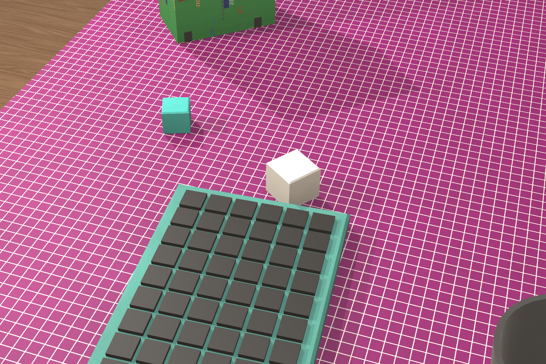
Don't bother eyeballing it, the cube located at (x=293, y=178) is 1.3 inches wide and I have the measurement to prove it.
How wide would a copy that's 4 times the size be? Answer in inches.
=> 5.2 inches
